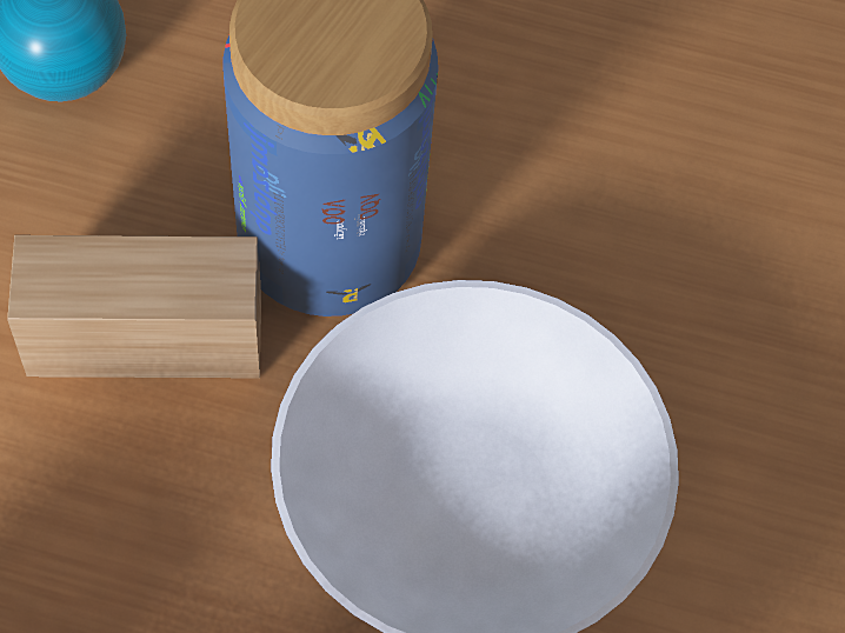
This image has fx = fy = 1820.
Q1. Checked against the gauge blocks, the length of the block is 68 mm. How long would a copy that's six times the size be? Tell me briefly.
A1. That comes to 408 mm.

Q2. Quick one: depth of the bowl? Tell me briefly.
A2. 514 mm.

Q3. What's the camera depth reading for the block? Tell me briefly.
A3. 494 mm from the camera.

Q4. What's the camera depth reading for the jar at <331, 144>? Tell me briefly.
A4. The depth is 450 mm.

